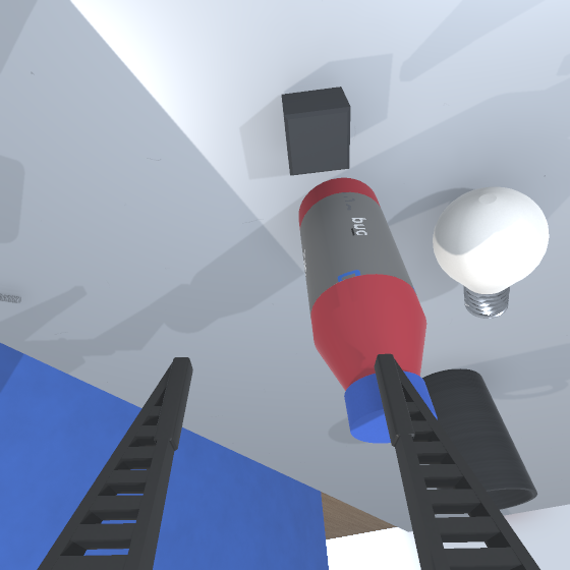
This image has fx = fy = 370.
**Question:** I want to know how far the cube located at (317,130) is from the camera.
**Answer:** Roughly 15.4 cm

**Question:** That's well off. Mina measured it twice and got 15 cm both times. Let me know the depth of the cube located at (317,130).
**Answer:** 15 cm

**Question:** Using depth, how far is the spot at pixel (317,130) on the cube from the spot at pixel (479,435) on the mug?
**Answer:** Roughly 27.9 cm

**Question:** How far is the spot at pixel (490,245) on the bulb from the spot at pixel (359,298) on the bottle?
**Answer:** Roughly 8.1 cm

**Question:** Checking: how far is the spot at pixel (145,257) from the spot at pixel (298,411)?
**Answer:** Roughly 24.5 cm

